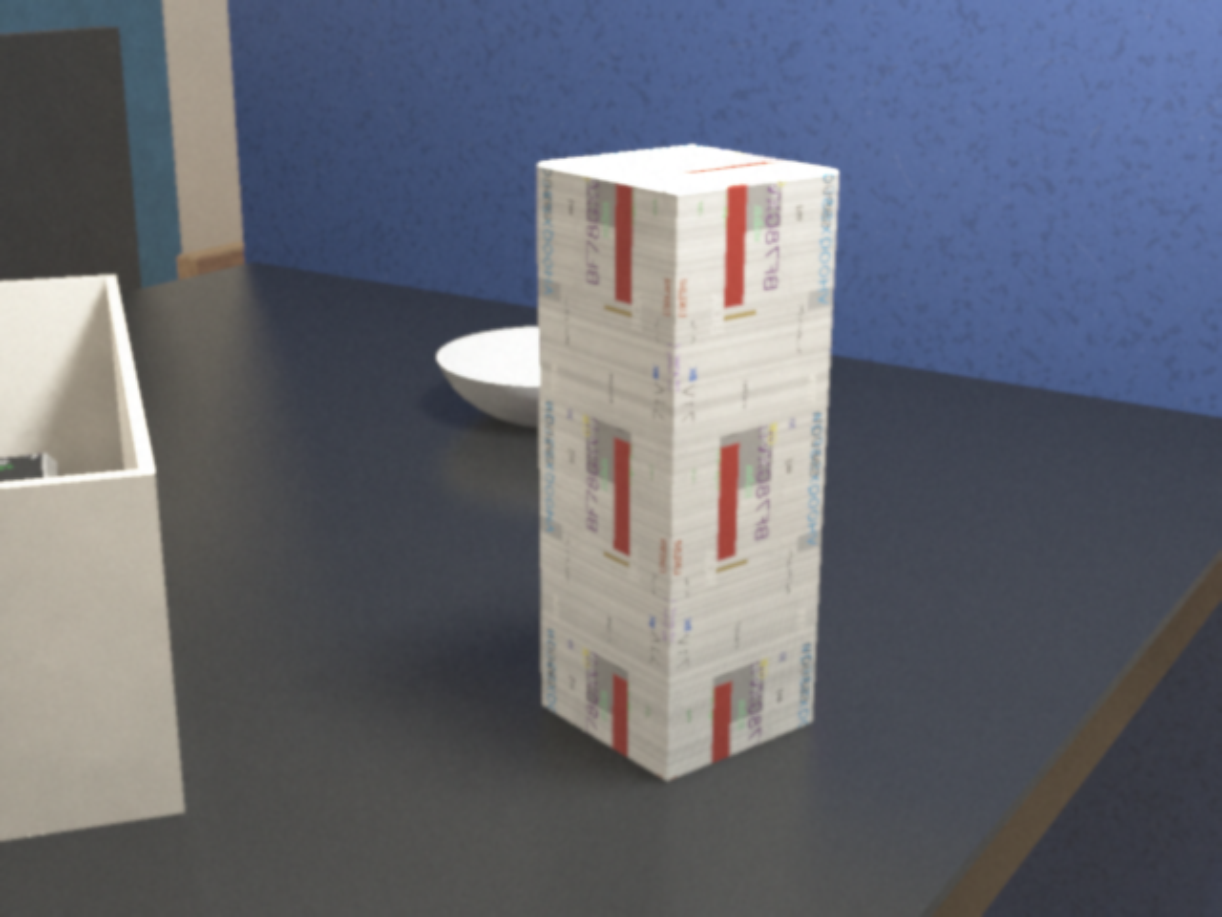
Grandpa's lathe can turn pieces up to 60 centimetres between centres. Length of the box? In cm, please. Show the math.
Distance from the camera ≈ 57.7 cm
Opposite edges: (687, 148), (687, 772)
Apparent size = 772 - 148 = 624 px
Focal length ≈ 1650 px
Physical size = distance from the camera * apparent size / focal length = 57.7 * 624 / 1650 = 21.8 cm
